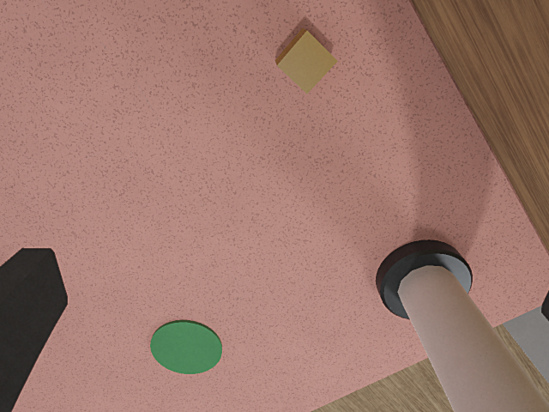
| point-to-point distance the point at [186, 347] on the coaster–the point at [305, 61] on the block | 34.2 cm |
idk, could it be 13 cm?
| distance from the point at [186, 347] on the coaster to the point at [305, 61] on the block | 34.2 cm |
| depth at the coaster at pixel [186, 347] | 45.1 cm |
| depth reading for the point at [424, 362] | 178.6 cm |
